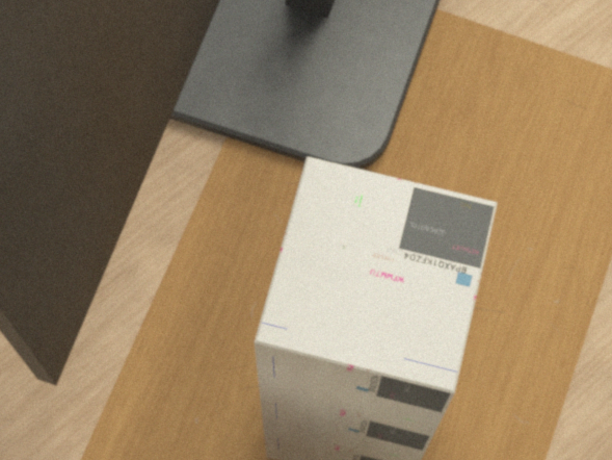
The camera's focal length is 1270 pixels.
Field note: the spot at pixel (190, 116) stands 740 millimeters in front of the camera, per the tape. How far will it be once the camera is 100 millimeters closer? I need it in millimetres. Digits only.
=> 640
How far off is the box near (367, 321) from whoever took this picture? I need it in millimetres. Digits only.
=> 472
